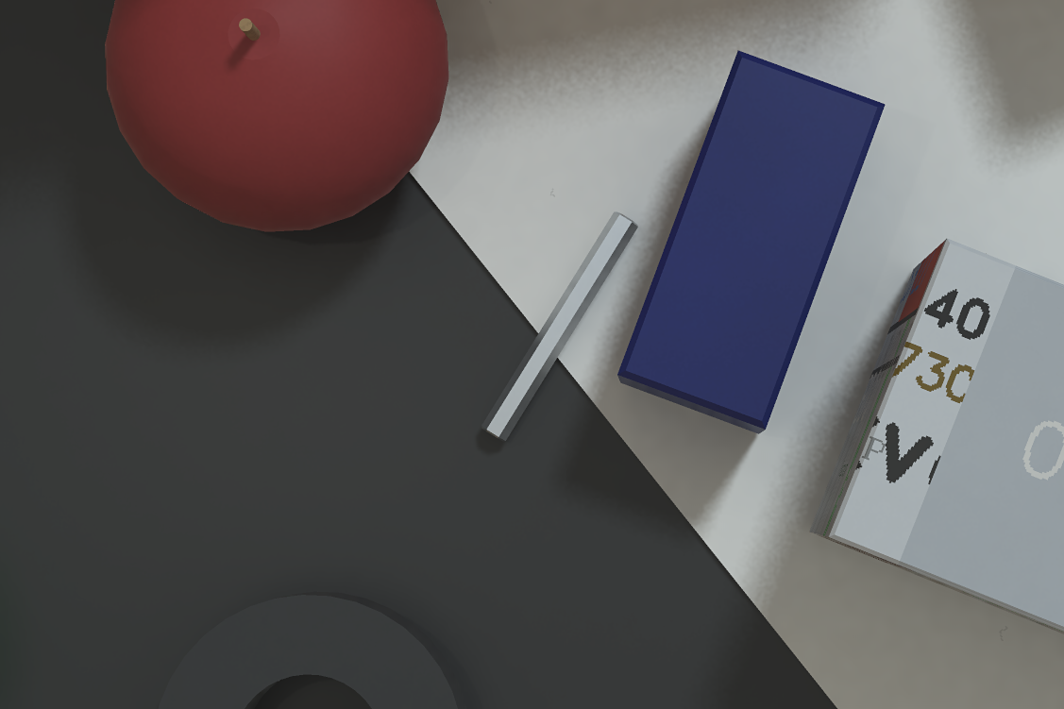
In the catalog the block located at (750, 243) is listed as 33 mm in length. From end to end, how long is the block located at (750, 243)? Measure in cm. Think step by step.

True size ≈ 3.3 cm (from the question)
So the length is 3.3 cm.
